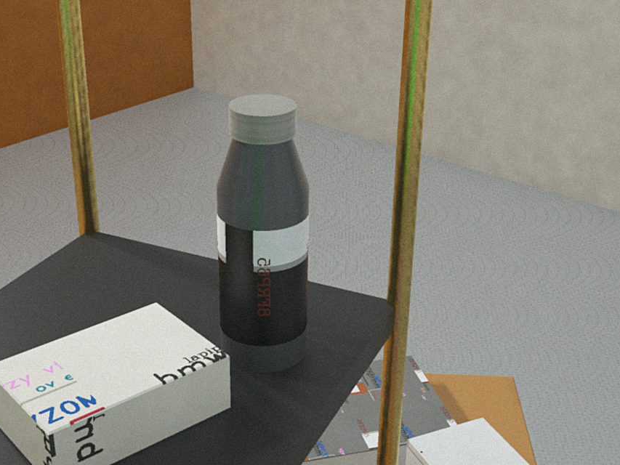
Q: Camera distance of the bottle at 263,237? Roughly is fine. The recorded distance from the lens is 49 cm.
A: 49 cm
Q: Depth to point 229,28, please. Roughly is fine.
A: 436 cm
